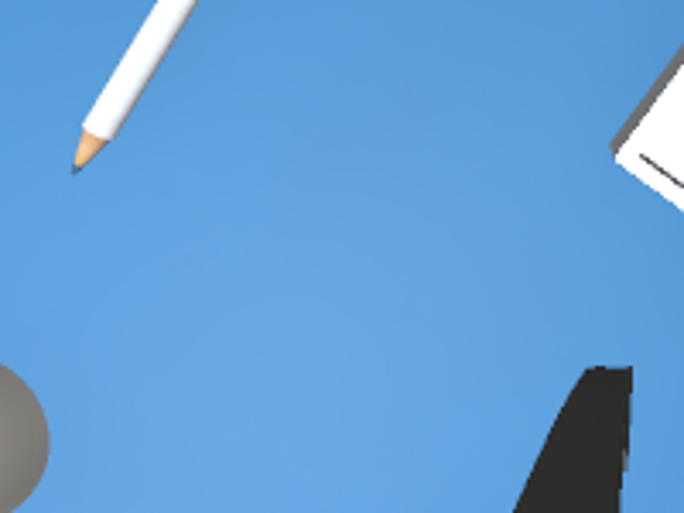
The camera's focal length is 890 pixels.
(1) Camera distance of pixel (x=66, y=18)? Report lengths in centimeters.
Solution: 34.6 centimeters
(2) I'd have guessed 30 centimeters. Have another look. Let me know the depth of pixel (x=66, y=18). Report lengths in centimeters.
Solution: 34.6 centimeters
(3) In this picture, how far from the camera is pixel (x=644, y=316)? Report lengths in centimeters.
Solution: 31.1 centimeters
